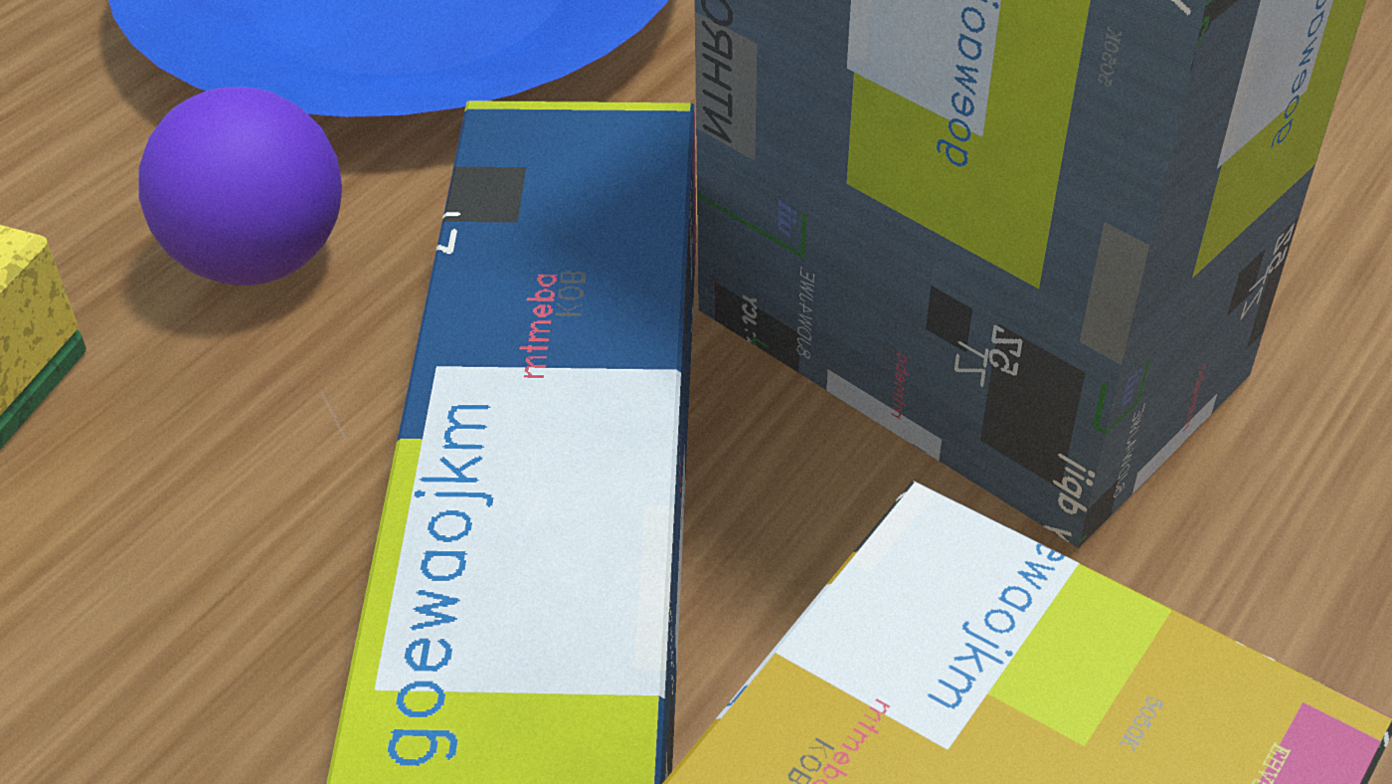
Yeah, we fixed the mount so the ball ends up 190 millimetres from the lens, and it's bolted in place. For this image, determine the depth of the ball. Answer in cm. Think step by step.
Depth = 19.0 cm (as stated)
No estimate is needed, so the answer is 19.0 cm.
